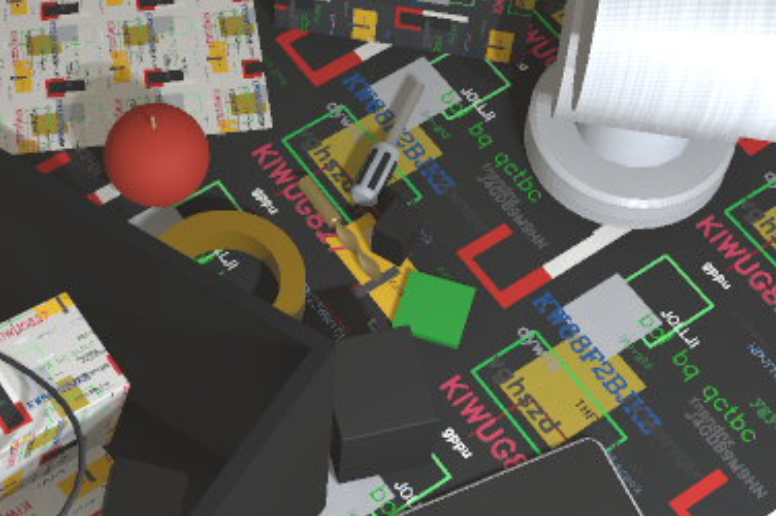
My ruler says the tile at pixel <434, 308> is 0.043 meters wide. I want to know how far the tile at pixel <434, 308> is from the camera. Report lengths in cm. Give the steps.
True span = 4.3 cm (from the question)
Endpoints: (400, 298), (465, 318)
Span in pixels = √((465 − 400)² + (318 − 298)²) = 68 px
Focal length ≈ 1680 px
Depth = focal length × true span / span in pixels = 1680 × 4.3 / 68 = 106.2 cm
